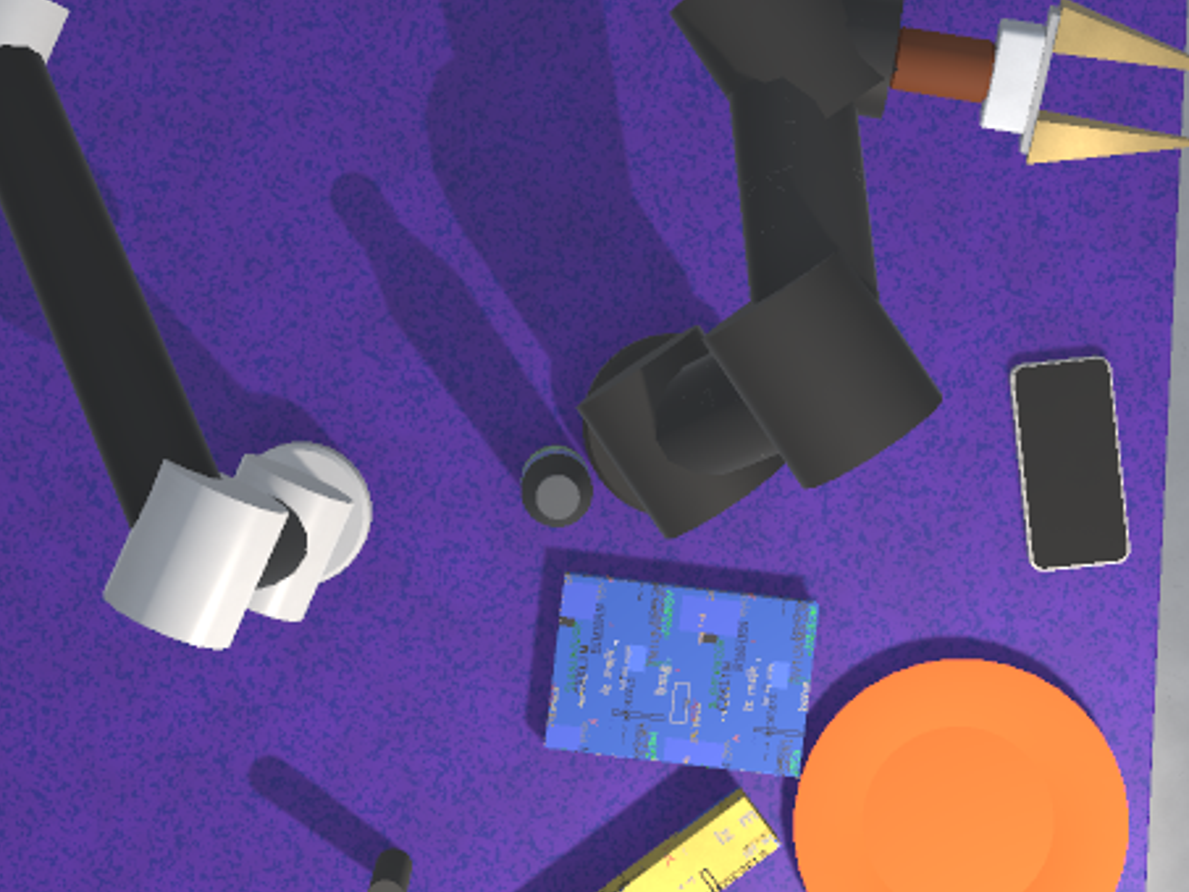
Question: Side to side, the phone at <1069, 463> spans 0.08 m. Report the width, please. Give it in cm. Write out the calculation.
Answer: Real size ≈ 8.0 cm (as stated)
So the width is 8.0 cm.
